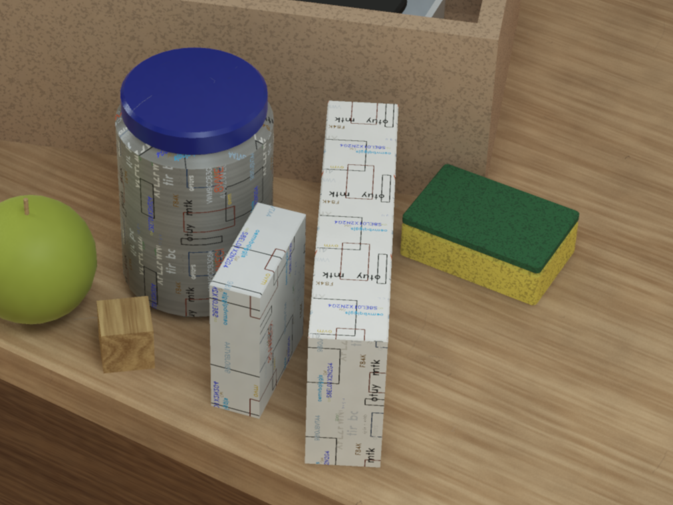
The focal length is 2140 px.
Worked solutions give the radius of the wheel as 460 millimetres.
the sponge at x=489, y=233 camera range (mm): 1199
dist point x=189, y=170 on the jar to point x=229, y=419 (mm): 134
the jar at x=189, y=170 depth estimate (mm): 1109
